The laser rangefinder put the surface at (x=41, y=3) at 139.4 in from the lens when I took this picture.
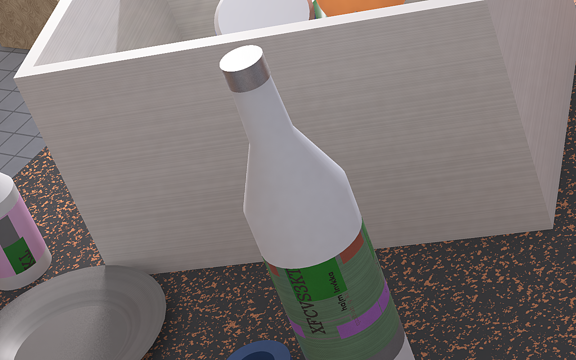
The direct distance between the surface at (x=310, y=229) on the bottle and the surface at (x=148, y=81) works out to 11.7 in.
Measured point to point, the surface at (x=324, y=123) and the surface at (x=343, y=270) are 8.8 in apart.
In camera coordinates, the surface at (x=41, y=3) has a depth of 139.4 in.
